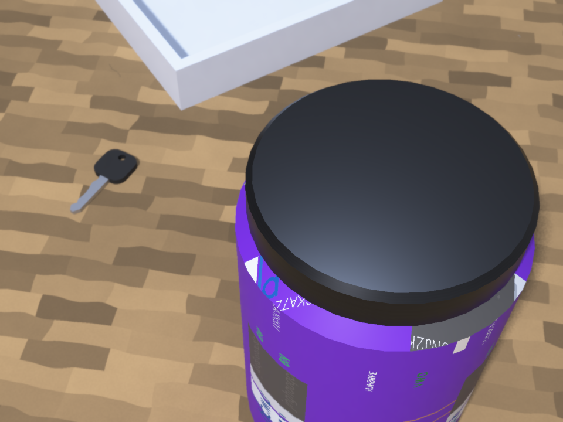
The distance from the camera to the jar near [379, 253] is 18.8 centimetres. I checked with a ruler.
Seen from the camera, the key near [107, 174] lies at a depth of 38.3 centimetres.
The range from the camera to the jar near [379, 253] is 18.8 centimetres.
